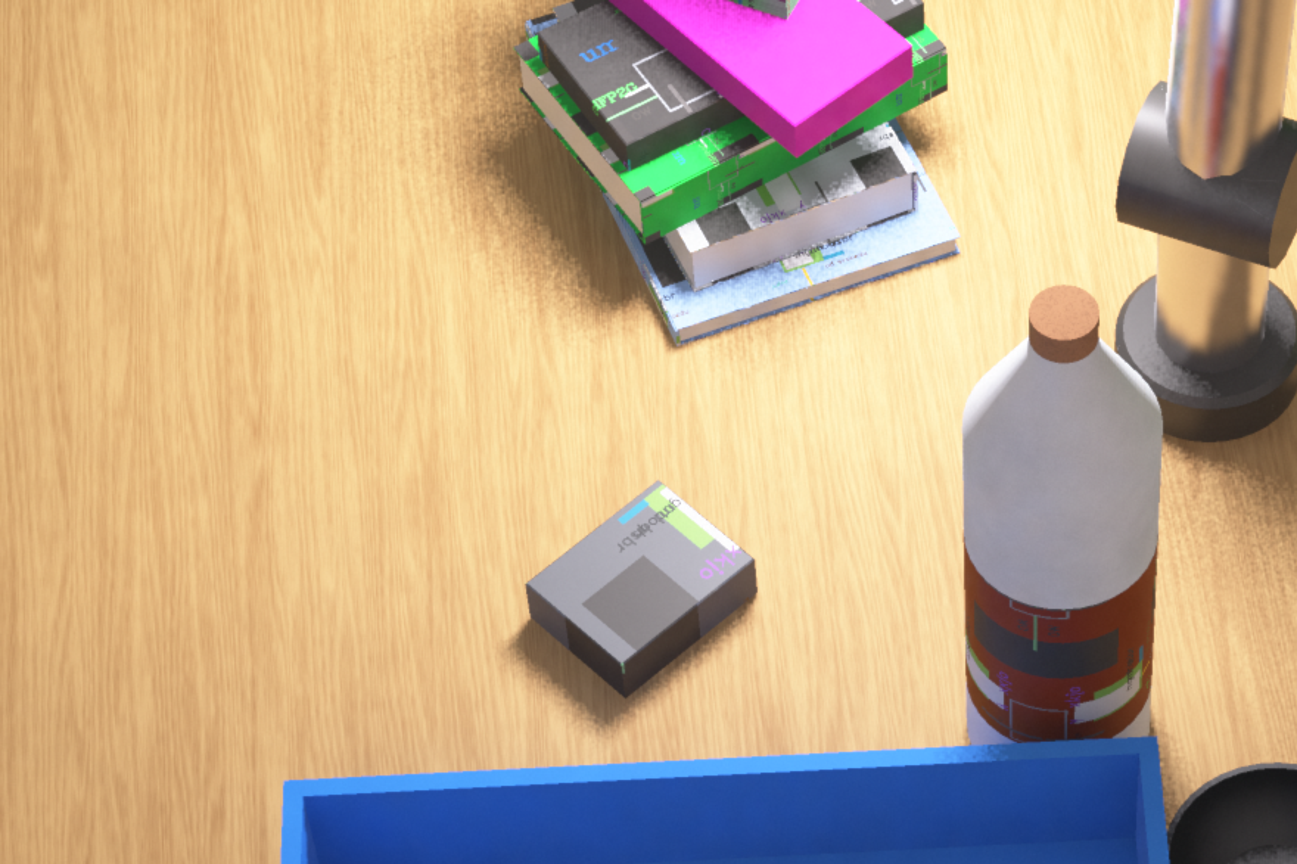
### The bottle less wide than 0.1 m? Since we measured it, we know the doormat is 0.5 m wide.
yes

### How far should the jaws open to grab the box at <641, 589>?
about 0.09 m

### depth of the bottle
about 2 m

